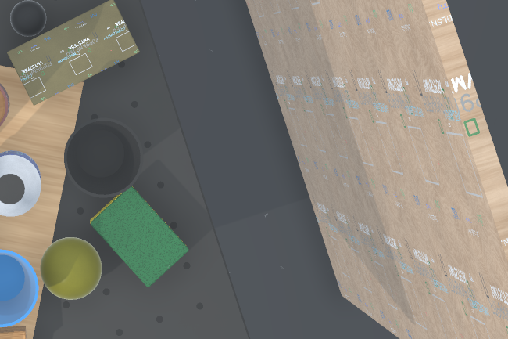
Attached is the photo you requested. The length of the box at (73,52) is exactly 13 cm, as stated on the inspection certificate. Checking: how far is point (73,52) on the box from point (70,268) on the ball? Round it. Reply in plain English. I get 24 cm.
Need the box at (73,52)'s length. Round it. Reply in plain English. 13 cm.
